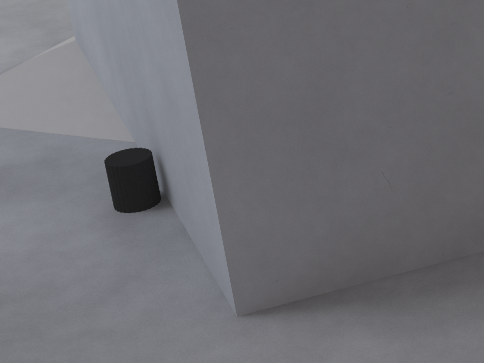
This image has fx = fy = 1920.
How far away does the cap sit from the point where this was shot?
about 83.6 centimetres
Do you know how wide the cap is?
about 2.1 centimetres
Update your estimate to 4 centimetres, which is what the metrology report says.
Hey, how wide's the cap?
4 centimetres
